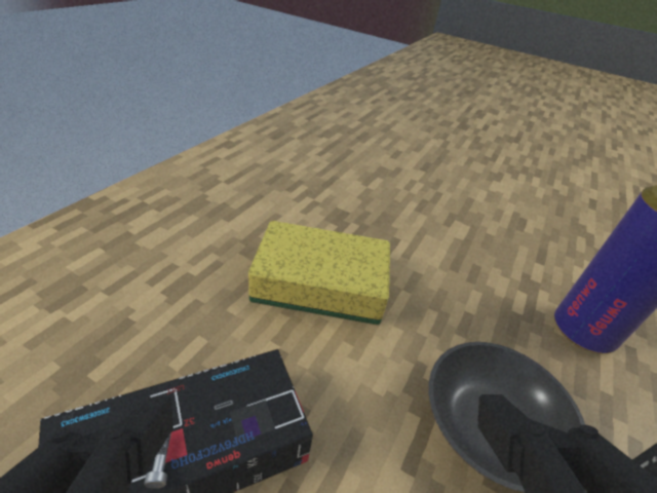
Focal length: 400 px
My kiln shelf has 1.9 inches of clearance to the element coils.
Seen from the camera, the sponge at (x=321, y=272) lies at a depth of 12.4 inches.
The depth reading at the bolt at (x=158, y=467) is 7.4 inches.
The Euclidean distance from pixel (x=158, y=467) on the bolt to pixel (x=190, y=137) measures 88.4 inches.
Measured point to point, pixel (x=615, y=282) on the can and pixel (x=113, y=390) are 14 inches apart.
